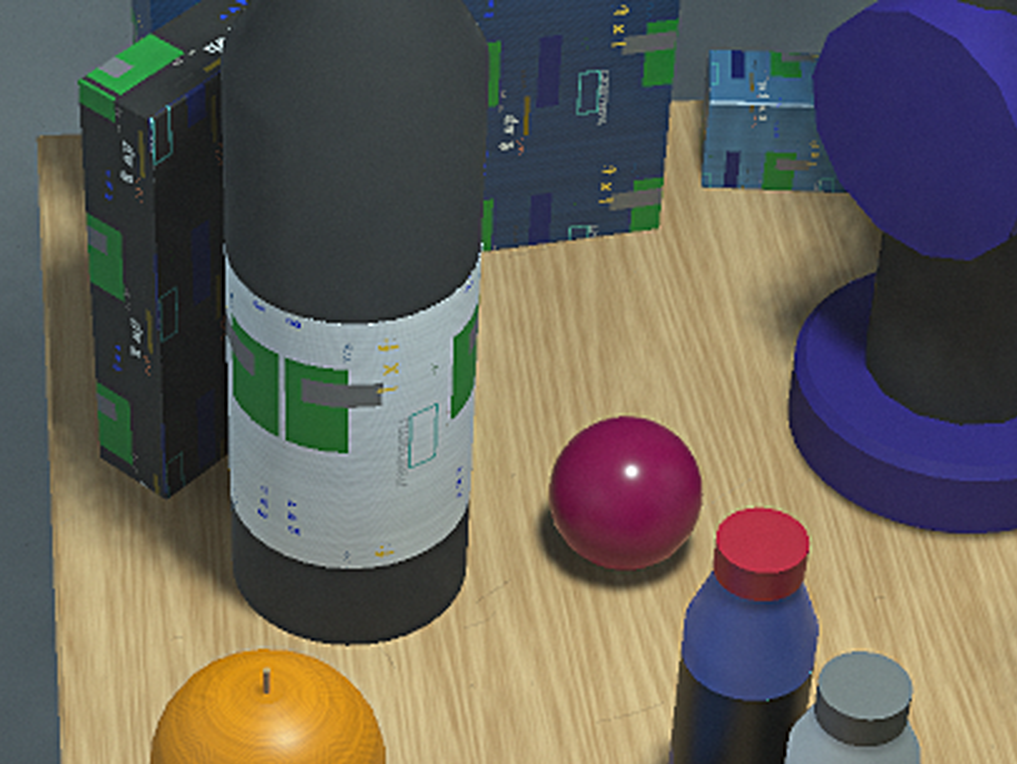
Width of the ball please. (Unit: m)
I'd estimate 0.06 metres.
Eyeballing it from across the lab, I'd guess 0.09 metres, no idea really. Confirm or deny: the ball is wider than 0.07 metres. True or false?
False
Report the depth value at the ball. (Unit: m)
Depth: 1.24 metres.
